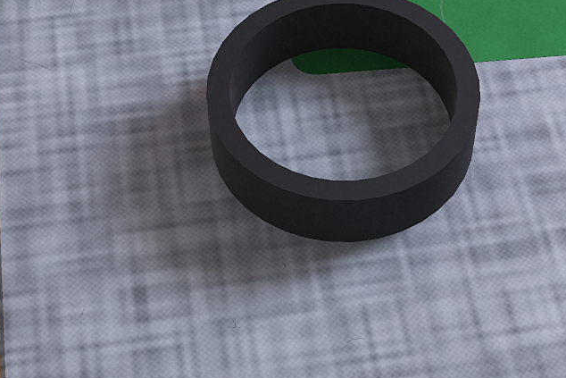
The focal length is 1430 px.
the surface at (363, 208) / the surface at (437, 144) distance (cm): 3.3
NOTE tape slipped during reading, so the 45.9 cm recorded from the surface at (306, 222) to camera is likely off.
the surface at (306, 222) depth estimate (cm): 46.2
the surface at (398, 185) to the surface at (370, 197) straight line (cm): 1
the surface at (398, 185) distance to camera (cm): 45.2
